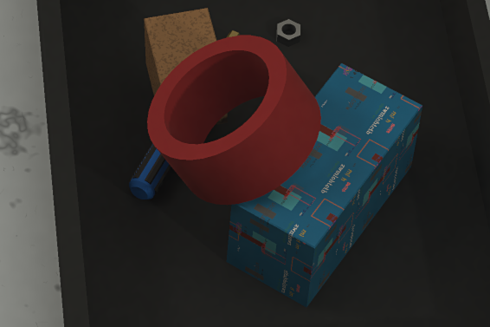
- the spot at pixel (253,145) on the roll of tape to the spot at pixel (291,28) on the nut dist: 23cm
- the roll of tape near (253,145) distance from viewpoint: 153cm
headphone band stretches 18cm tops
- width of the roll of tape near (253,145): 10cm
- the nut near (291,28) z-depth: 174cm
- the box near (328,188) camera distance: 157cm
